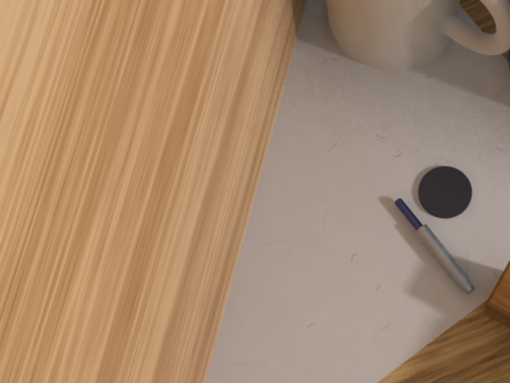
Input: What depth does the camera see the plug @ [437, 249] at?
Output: It's about 75.1 cm away.
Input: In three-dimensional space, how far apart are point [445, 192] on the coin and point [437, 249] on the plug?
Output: roughly 3 cm
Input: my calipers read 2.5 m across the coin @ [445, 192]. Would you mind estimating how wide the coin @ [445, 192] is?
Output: About 2.5 cm, going by the photo. Is 2.5 m a typo?
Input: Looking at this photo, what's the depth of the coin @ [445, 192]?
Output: Looks like 76.6 cm.
